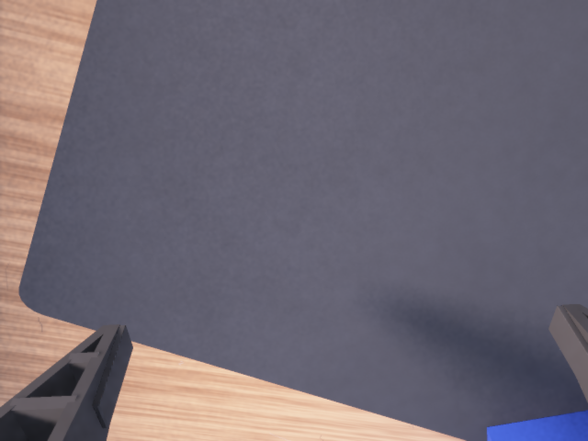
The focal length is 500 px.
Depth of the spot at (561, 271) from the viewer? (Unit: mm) 187 millimetres
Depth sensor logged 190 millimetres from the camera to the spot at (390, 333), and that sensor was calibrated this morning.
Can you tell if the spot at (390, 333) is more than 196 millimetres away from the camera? no
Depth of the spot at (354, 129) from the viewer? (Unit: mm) 141 millimetres
